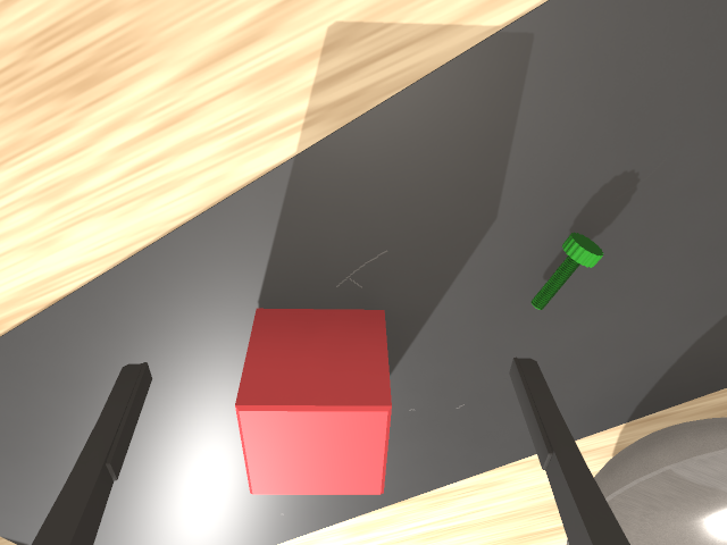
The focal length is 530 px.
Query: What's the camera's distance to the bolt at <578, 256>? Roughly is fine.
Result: 20 cm
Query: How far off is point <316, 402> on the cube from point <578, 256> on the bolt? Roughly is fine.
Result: 11 cm
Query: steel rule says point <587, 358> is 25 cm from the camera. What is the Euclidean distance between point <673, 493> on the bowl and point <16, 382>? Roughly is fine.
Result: 36 cm
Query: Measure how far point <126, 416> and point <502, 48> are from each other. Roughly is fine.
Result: 15 cm
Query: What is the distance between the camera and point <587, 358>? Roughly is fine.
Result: 25 cm
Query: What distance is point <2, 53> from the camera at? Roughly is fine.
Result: 17 cm
